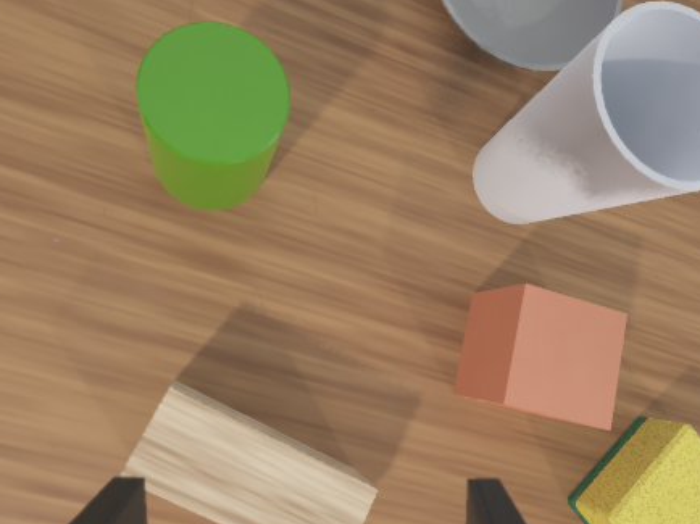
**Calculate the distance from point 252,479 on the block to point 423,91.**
0.204 meters

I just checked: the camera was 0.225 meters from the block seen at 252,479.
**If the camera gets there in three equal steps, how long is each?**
0.075 meters

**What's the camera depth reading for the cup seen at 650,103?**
0.253 meters

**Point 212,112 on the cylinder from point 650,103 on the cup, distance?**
0.182 meters

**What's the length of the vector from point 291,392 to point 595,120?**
0.17 meters

